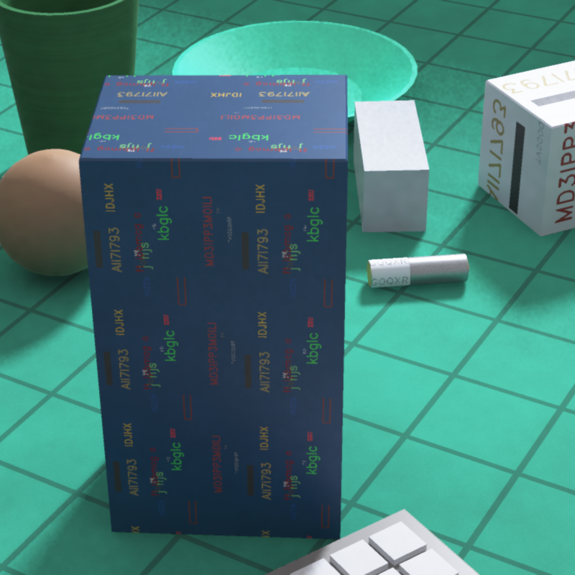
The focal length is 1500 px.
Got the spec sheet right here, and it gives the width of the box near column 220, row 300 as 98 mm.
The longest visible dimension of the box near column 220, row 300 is 195 mm.
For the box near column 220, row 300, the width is 98 mm.
